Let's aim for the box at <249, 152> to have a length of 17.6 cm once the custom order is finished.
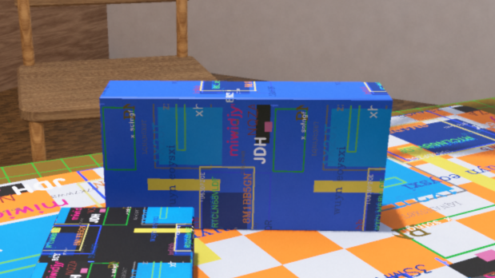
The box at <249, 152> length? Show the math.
Depth ≈ 44.0 cm
Edge pixels: (102, 153), (386, 157)
Size in pixels = √((386 - 102)² + (157 - 153)²) = 284 px
Focal length ≈ 740 px
True size = depth × size in pixels / focal length = 44.0 × 284 / 740 = 16.9 cm
